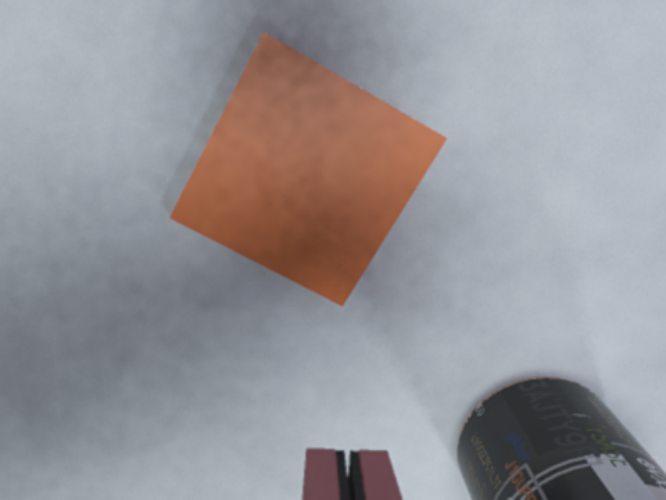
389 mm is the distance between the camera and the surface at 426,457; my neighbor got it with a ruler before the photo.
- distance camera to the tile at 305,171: 322 mm.
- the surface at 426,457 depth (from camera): 389 mm.
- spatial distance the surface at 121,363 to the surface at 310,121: 175 mm.
